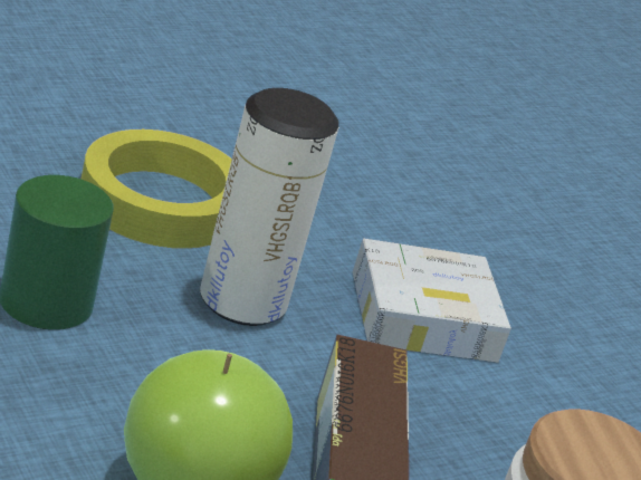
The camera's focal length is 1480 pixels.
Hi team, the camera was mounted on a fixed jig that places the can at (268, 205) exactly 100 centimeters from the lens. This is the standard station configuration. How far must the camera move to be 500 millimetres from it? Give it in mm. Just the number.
500
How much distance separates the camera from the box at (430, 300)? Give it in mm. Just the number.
1083
